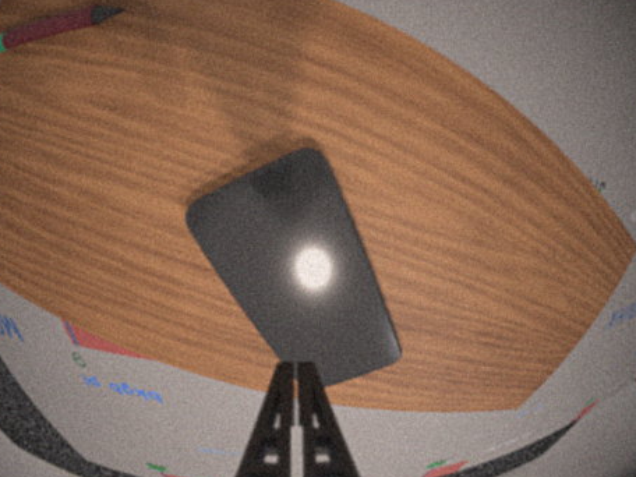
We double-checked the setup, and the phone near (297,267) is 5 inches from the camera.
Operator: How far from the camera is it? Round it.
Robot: 5 inches from the camera.
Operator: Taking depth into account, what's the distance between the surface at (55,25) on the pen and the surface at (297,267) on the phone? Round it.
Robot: Straight line: 6 inches.
